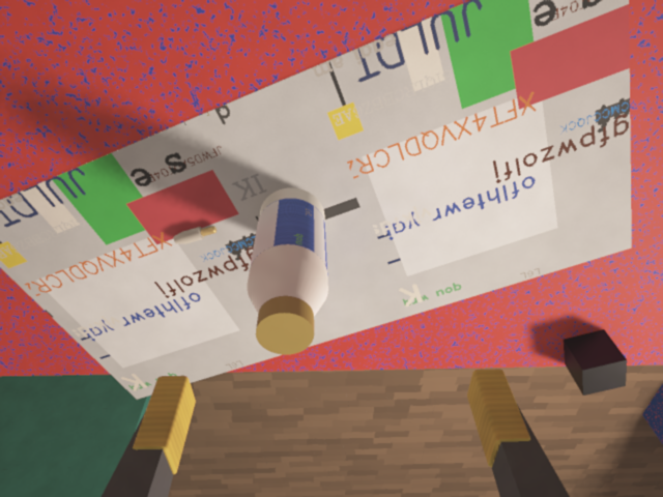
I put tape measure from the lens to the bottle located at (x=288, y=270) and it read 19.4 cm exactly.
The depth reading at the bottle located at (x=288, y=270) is 19.4 cm.
